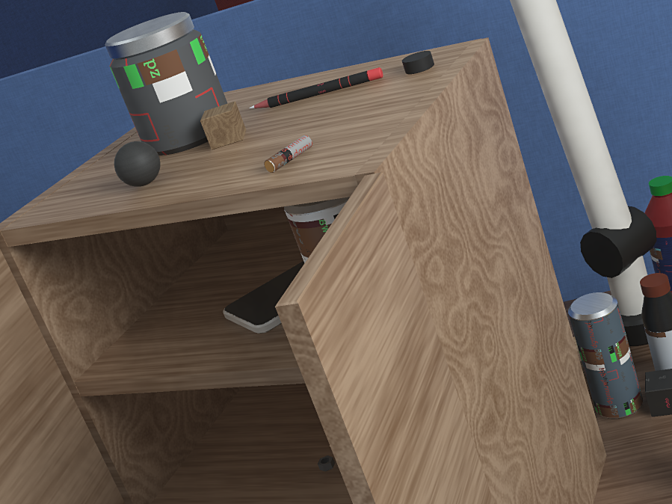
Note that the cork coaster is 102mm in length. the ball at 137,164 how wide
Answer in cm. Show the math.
Distance from the camera: about 84.8 cm
Edges: (121, 148), (152, 179)
Span in pixels = sqrt((152 - 121)^2 + (179 - 148)^2) = 44 px
Focal length: about 1070 px
Real span = distance from the camera * span in pixels / focal length = 84.8 * 44 / 1070 = 3.5 cm
